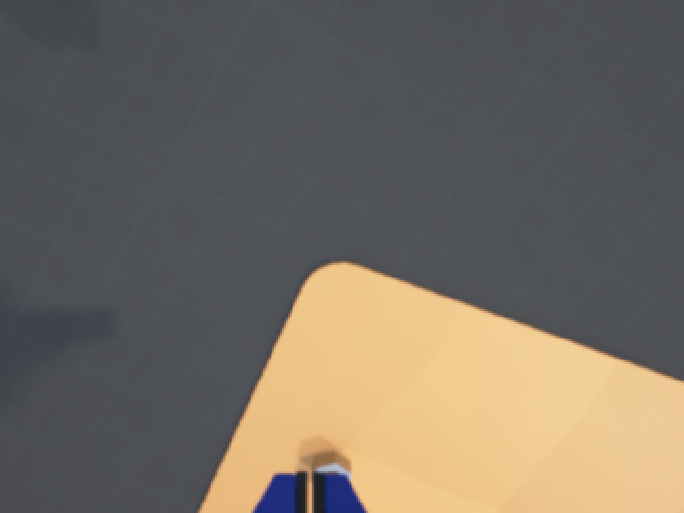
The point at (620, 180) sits 165 mm from the camera.
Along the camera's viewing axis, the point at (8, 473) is 197 mm out.
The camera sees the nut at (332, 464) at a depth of 193 mm.
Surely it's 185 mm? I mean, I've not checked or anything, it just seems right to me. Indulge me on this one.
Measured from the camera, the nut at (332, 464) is 193 mm away.
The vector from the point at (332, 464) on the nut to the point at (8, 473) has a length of 88 mm.
